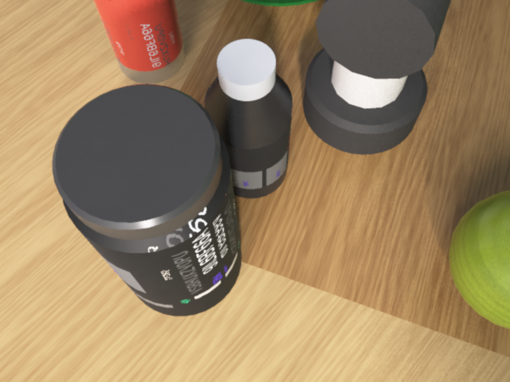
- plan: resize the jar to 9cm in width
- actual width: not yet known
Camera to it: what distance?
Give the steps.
Actual size ≈ 6.6 cm
Endpoints: (81, 232), (230, 171)
Size in pixels = √((230 − 81)² + (232 − 171)²) = 161 px
Focal length ≈ 520 px
Distance from the camera = focal length × actual size ÷ size in pixels = 520 × 6.6 ÷ 161 = 21.3 cm
